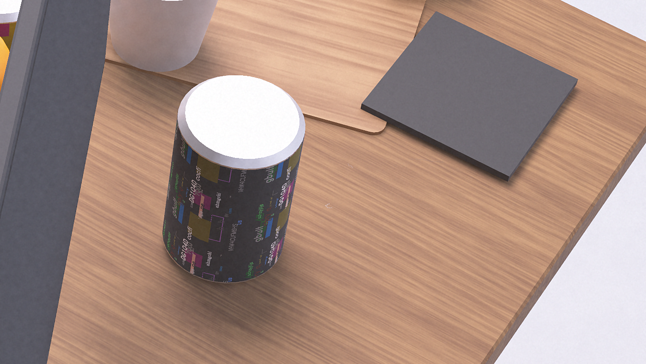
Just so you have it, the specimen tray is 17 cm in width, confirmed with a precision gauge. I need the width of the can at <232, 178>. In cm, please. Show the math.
Distance from the camera ≈ 130.8 cm
Edges: (170, 171), (294, 187)
Size in pixels = sqrt((294 - 170)^2 + (187 - 171)^2) = 125 px
Focal length ≈ 2250 px
Real size = distance from the camera * size in pixels / focal length = 130.8 * 125 / 2250 = 7.3 cm
